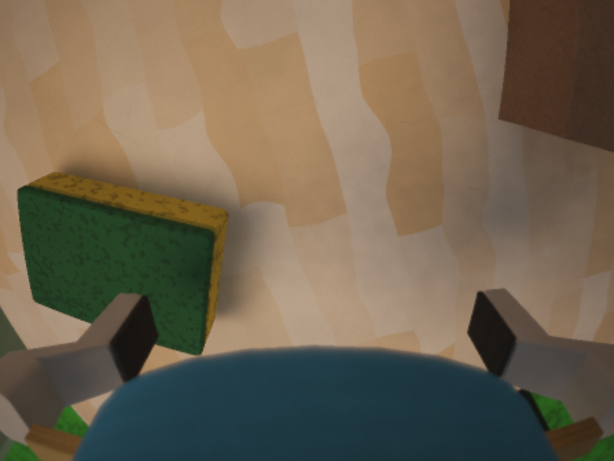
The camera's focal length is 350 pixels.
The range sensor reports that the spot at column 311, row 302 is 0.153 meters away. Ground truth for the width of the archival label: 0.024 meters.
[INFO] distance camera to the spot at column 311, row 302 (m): 0.153
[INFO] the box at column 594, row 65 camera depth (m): 0.07
